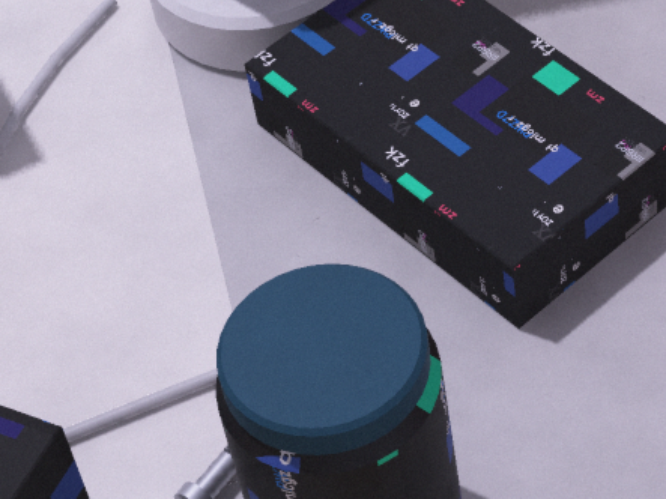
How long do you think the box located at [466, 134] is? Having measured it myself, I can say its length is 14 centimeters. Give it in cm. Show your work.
Actual size = 14.0 cm (given)
There's nothing to calculate: the length is 14.0 cm.
